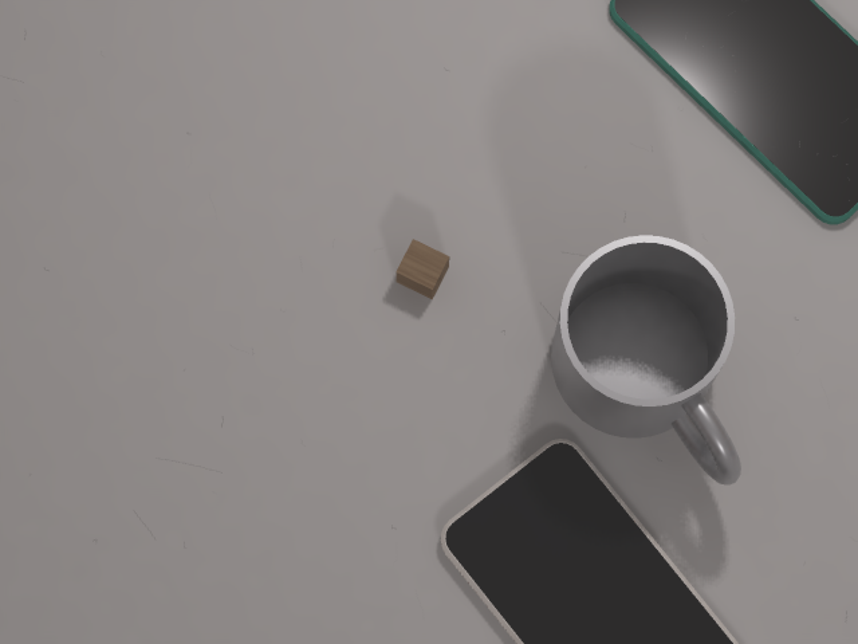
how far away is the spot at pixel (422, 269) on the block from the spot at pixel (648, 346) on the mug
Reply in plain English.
10.4 cm or so.

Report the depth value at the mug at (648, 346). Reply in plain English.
Depth: 109.4 cm.

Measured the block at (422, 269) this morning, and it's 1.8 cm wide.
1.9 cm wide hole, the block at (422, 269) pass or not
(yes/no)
yes

